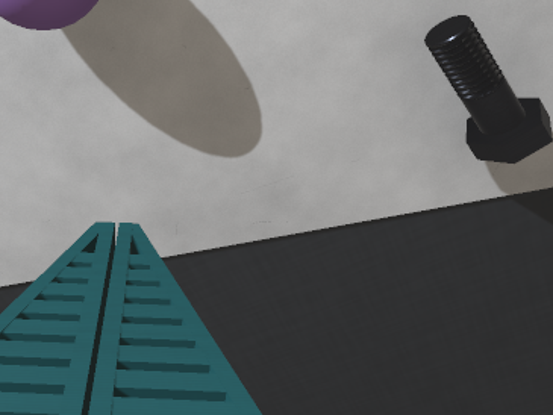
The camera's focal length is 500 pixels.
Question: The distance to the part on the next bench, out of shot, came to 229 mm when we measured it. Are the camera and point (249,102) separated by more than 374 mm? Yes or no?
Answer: No

